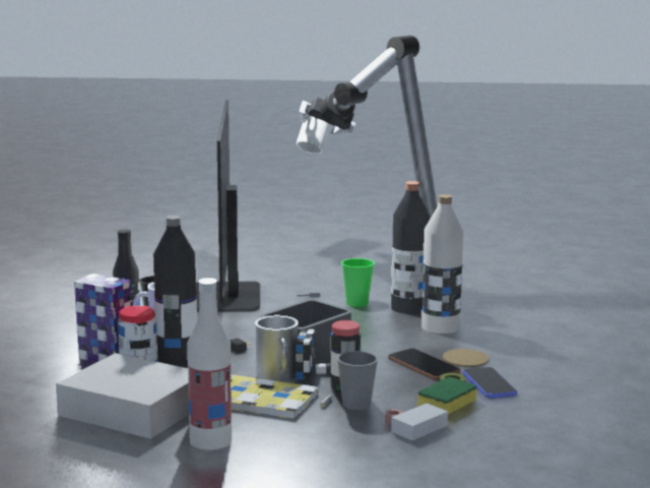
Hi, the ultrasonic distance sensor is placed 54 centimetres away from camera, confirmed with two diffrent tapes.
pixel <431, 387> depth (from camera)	228 centimetres
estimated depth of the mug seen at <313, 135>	309 centimetres
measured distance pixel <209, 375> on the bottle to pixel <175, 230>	47 centimetres
